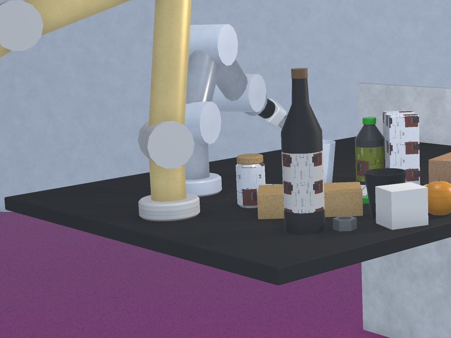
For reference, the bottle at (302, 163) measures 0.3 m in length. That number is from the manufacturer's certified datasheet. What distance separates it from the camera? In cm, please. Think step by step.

Real size = 30.0 cm (your figure)
Opposite edges: (299, 68), (304, 234)
Apparent size = √((304 - 299)² + (234 - 68)²) = 166 px
Focal length ≈ 1080 px
Depth = focal length · real size / apparent size = 1080 · 30.0 / 166 = 195.2 cm
